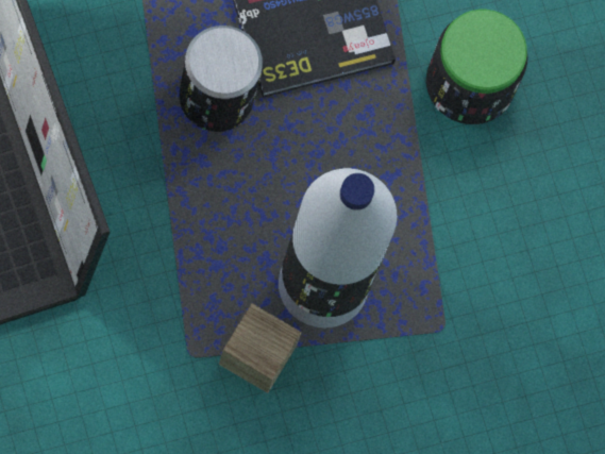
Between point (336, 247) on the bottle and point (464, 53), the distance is 1 ft.
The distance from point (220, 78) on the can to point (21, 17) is 0.7 ft.
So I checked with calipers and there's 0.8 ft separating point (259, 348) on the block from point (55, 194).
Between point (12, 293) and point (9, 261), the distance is 0.1 ft.
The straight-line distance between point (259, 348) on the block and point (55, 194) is 0.8 ft.
